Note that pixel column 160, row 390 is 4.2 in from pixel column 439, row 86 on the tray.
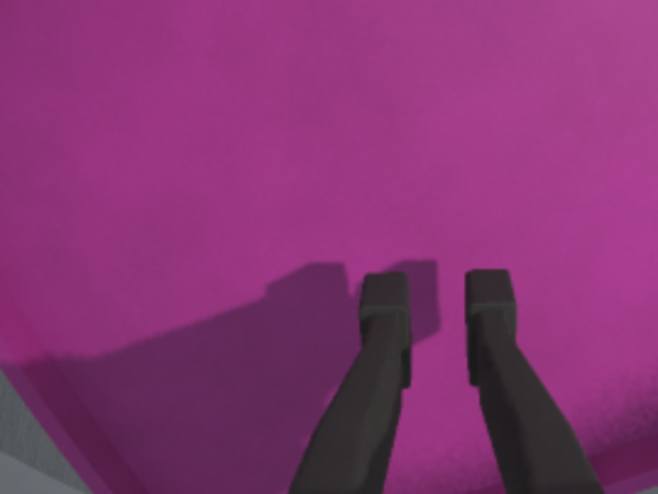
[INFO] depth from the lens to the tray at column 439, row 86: 5.5 in
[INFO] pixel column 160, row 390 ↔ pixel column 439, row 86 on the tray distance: 4.2 in
